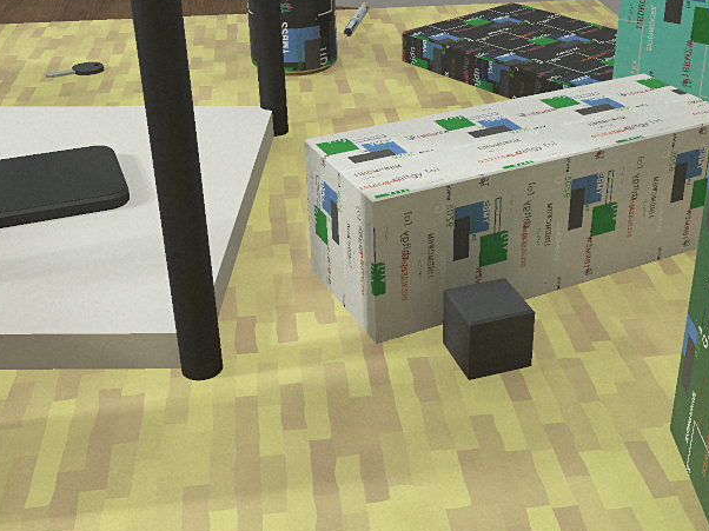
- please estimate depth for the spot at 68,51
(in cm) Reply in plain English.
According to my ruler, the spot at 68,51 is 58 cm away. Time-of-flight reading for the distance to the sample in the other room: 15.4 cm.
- The z-distance from the camera to the spot at 68,51 is 58 cm.
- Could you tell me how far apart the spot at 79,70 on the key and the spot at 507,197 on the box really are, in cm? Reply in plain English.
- The straight-line distance between the spot at 79,70 on the key and the spot at 507,197 on the box is 32 cm.
